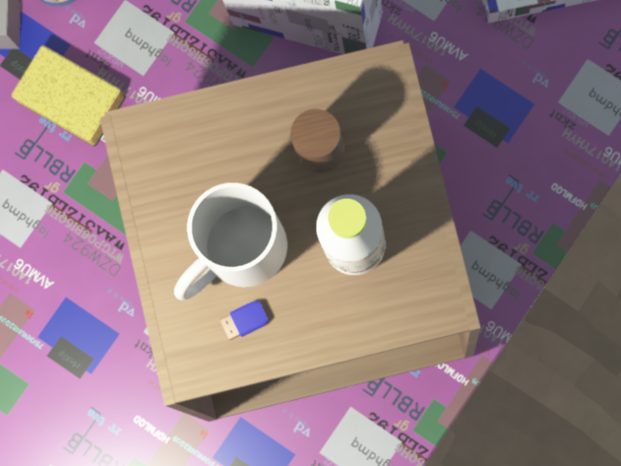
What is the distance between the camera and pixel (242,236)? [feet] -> 5 ft
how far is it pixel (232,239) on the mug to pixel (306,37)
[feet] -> 1.2 ft
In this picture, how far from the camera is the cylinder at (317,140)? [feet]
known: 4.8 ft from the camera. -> 4.8 ft
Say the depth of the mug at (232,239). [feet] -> 5 ft
